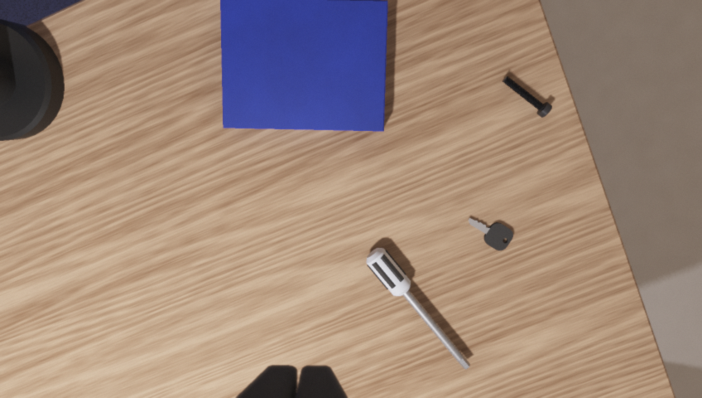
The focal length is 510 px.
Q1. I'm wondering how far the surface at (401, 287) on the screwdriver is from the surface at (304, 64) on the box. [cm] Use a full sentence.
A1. Measured point to point, the surface at (304, 64) on the box and the surface at (401, 287) on the screwdriver are 18.4 cm apart.

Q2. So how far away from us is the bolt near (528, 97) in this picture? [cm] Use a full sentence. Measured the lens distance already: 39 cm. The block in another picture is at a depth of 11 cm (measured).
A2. Relative to the camera, the bolt near (528, 97) sits at a depth of 39 cm.

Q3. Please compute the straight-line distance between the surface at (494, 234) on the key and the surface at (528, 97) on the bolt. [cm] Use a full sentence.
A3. The straight-line distance between the surface at (494, 234) on the key and the surface at (528, 97) on the bolt is 10.9 cm.

